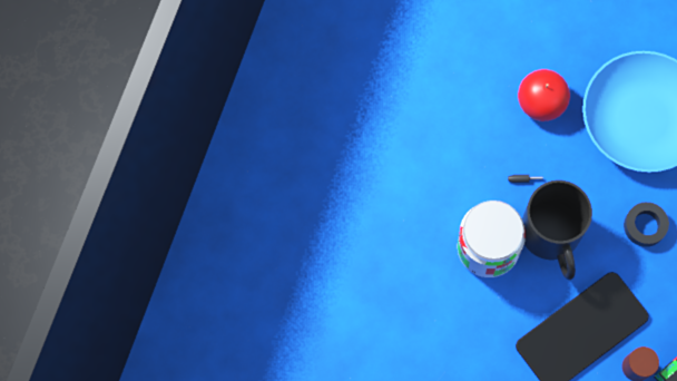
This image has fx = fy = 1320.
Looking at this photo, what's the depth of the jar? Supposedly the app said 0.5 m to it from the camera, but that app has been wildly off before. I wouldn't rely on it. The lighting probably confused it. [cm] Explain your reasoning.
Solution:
True span ~ 7.8 cm
Opposite edges: (461, 224), (519, 253)
Apparent span = sqrt((519 - 461)**2 + (253 - 224)**2) = 65 px
Distance from the camera = focal length * true span / apparent span = 1320 * 7.8 / 65 = 158.4 cm
